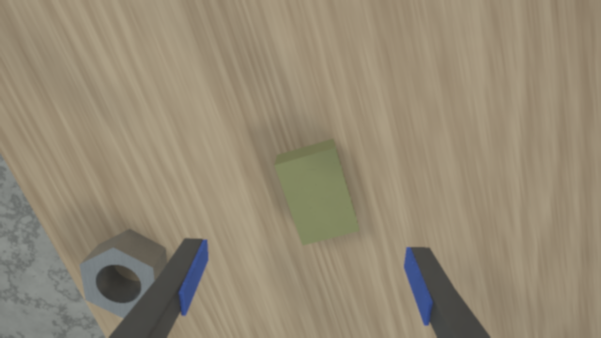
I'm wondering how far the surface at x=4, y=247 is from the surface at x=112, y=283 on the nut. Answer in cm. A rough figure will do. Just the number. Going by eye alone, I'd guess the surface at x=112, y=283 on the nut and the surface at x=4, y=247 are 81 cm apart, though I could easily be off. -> 110
